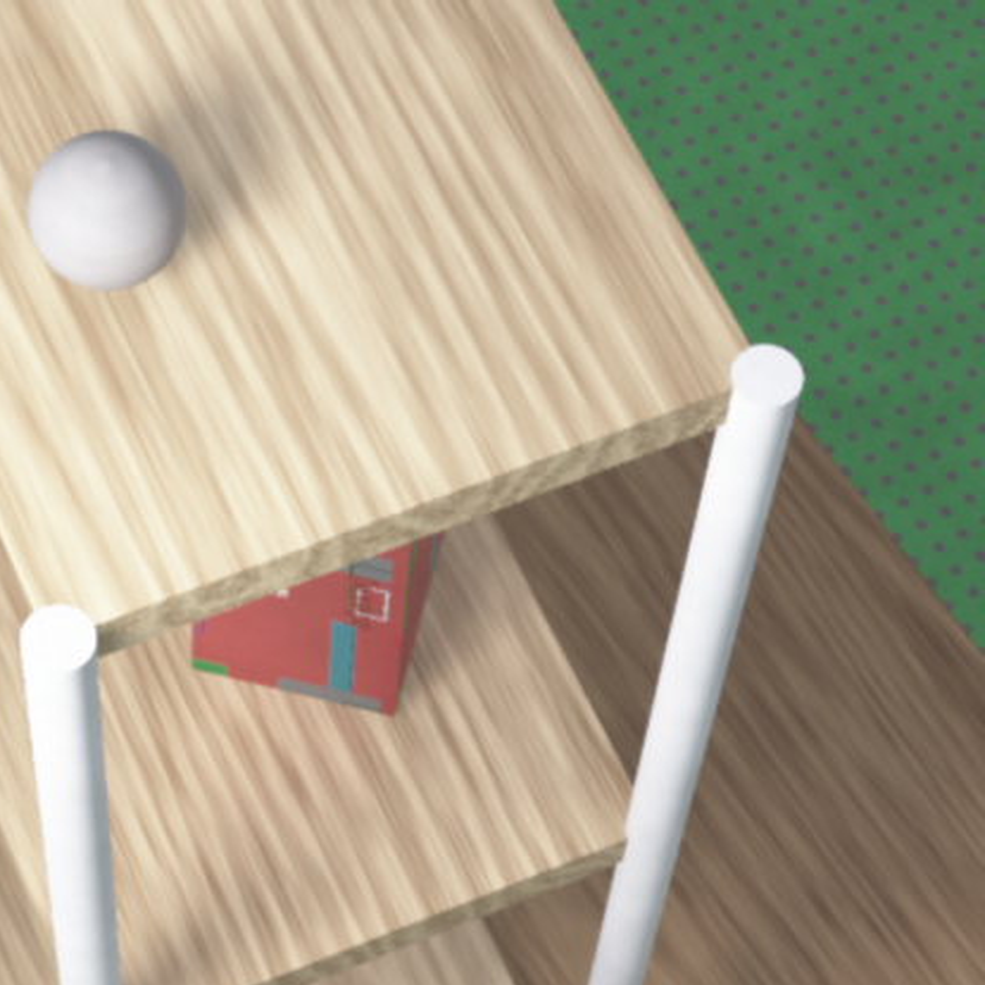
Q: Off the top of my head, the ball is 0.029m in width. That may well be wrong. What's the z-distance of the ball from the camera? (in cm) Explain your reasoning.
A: True span ≈ 3.9 cm
Endpoints: (29, 210), (186, 210)
Span in pixels = 186 - 29 = 157 px
Focal length ≈ 3600 px
Distance = focal length * true span / span in pixels = 3600 * 3.9 / 157 = 89.4 cm
